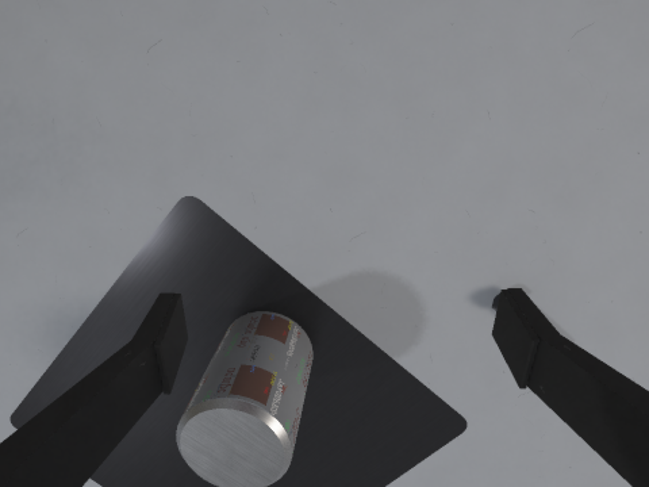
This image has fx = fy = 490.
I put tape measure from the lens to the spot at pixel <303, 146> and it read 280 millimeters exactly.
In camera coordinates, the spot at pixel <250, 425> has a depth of 243 millimeters.
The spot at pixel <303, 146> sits 280 millimeters from the camera.
